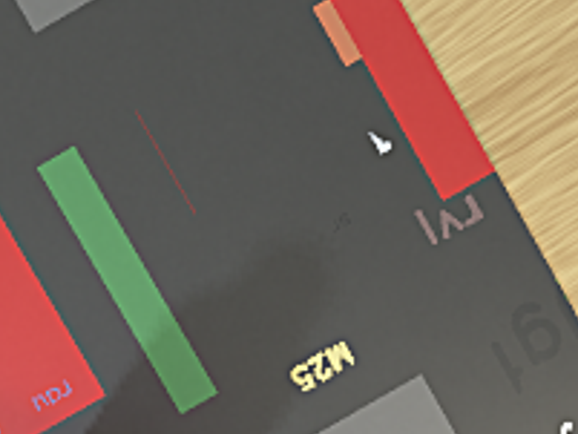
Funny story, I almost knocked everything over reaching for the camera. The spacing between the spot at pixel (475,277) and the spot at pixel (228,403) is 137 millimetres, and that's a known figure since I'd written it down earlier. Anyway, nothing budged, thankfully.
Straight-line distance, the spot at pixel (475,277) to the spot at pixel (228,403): 137 millimetres.
